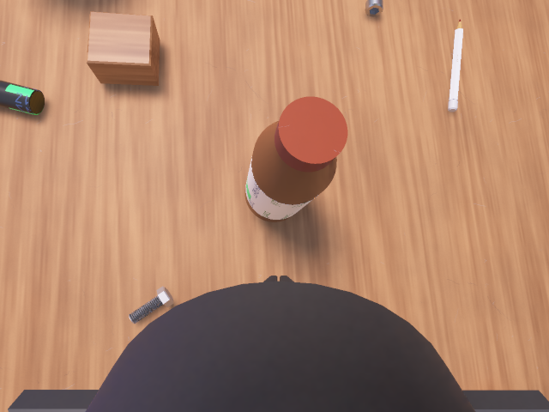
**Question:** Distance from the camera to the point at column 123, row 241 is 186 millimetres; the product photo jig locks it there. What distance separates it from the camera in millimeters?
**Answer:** Depth: 186 millimetres.

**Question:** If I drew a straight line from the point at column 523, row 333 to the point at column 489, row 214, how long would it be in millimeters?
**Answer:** I get 73 millimetres.

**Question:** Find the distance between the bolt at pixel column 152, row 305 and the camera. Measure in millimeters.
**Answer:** 176 millimetres.

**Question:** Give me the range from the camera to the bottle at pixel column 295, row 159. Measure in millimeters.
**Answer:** Depth: 106 millimetres.

